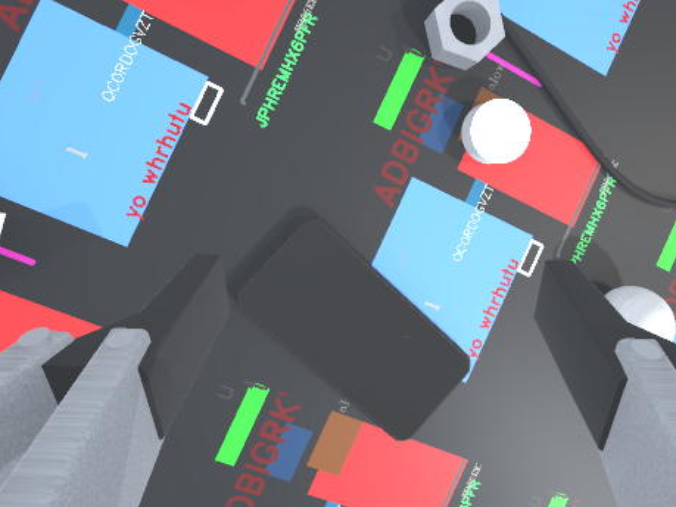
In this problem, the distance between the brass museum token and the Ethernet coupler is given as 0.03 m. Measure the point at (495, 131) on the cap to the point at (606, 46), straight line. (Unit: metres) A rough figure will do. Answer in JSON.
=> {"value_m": 0.1}
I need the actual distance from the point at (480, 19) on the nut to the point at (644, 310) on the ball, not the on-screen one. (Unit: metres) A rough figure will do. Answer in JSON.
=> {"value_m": 0.2}
